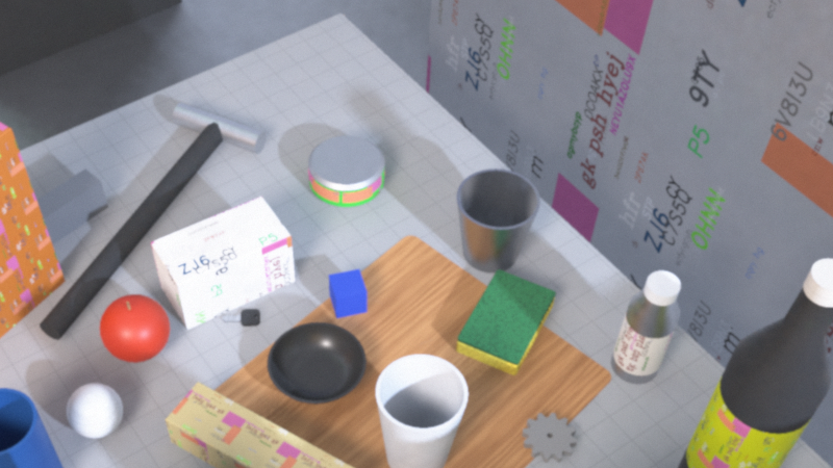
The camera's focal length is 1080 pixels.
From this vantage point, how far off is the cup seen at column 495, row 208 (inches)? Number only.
45.2
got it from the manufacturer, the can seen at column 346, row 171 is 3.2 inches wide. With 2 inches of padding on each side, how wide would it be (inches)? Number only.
7.2
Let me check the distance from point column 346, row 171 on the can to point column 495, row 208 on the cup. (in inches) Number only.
6.6
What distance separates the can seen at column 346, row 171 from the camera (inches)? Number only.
45.9
